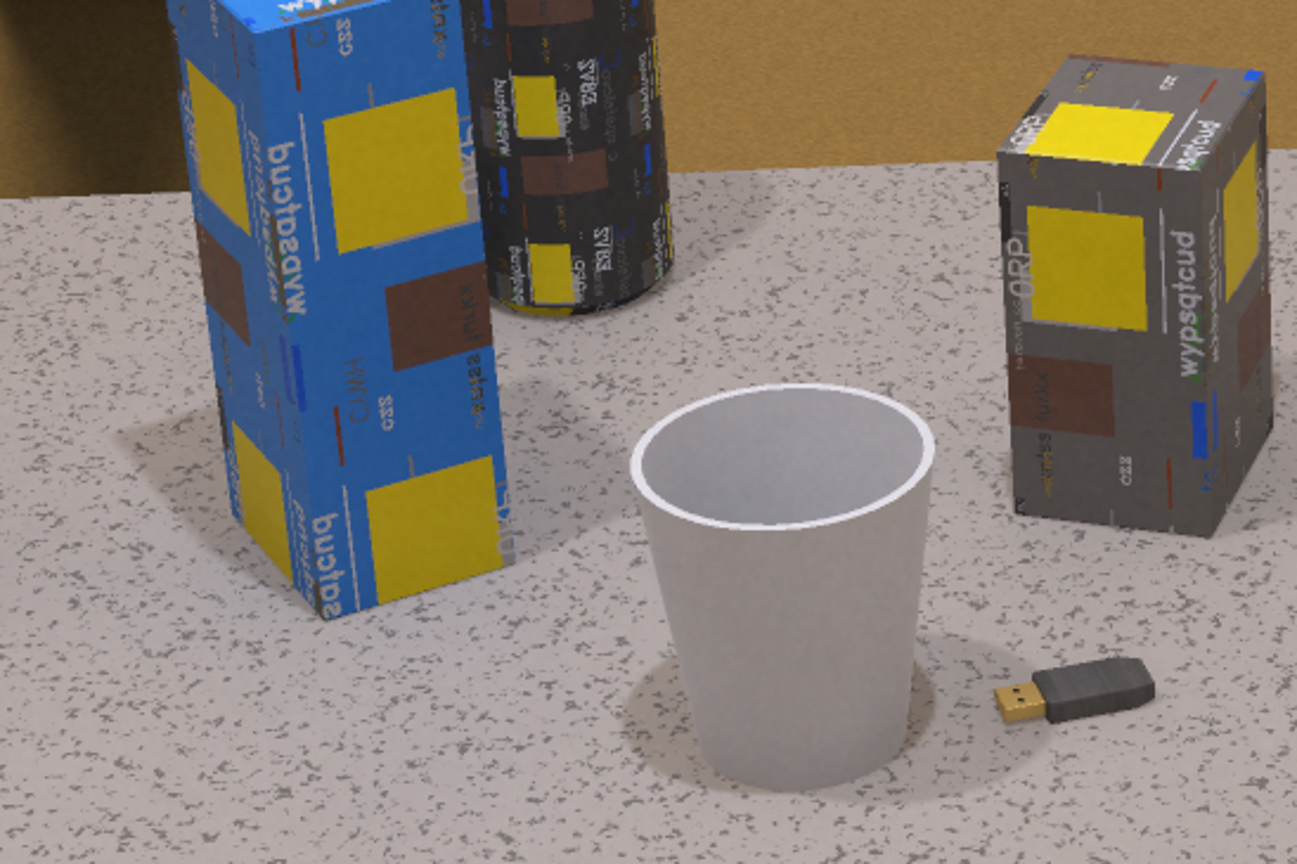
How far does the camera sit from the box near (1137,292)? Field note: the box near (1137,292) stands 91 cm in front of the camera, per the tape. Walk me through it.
Distance = 91.0 cm (given)
Answer: 91.0 cm
